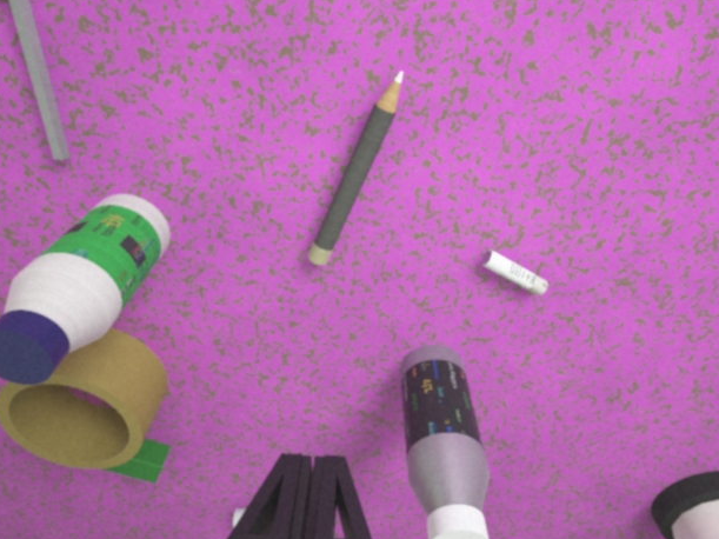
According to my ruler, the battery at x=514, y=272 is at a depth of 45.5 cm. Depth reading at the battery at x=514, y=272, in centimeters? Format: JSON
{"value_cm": 45.5}
